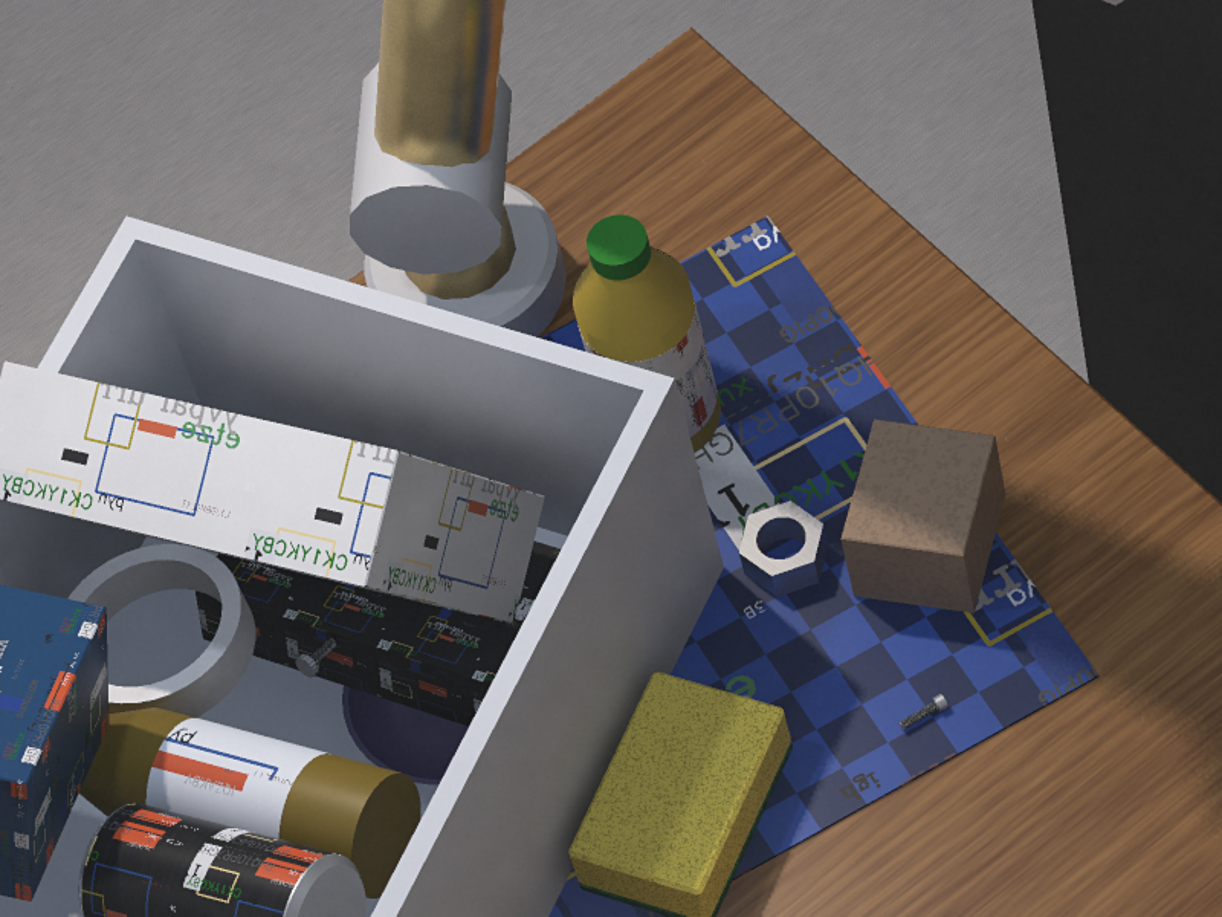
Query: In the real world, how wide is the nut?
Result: 0.04 m
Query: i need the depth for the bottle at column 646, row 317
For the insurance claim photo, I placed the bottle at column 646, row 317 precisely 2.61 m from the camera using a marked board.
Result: 2.61 m
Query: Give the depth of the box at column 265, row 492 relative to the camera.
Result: 2.46 m
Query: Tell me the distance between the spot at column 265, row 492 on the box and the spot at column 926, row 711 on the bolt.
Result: 0.35 m
